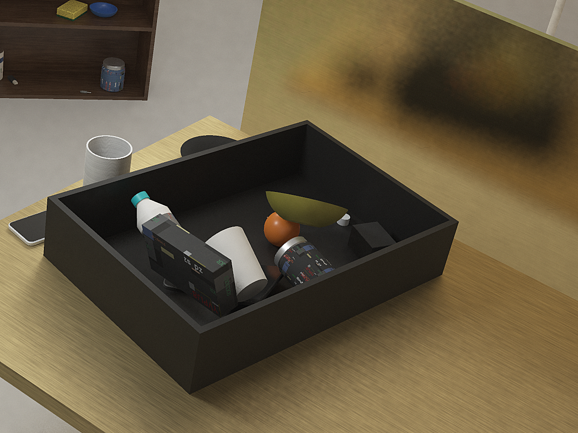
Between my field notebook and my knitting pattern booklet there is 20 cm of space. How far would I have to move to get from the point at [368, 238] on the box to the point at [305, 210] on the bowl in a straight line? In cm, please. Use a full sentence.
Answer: As the crow flies, the point at [368, 238] on the box to the point at [305, 210] on the bowl is 18 cm.
